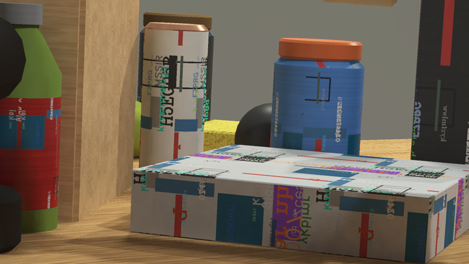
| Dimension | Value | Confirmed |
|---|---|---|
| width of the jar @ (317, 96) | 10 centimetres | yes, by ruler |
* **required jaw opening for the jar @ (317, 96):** 10 centimetres
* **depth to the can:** 156.2 centimetres
